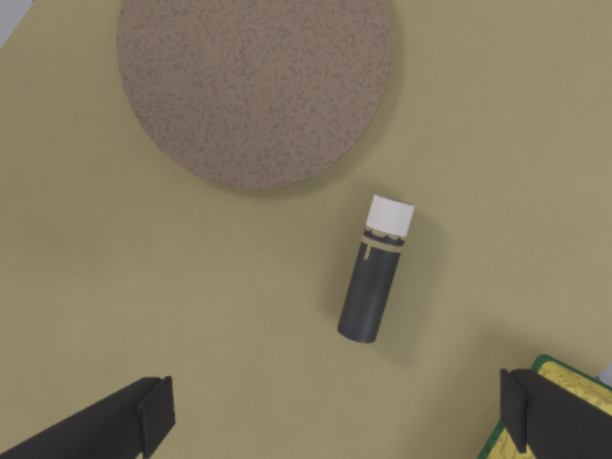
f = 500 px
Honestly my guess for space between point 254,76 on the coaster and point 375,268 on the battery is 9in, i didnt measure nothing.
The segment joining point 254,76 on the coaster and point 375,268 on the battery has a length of 3in.
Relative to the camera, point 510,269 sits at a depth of 7in.
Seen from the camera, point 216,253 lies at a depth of 7in.
